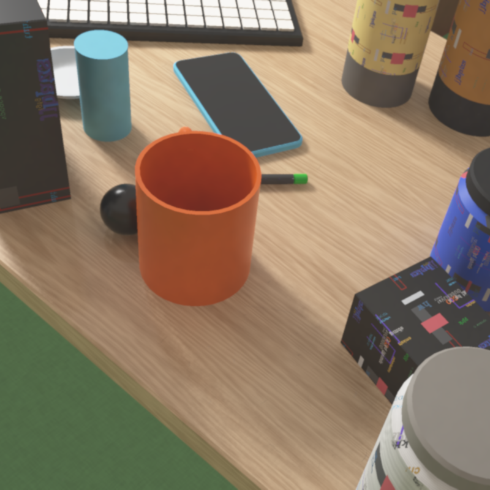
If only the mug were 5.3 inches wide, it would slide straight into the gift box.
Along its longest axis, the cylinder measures 3.7 inches.
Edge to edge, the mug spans 3.1 inches.
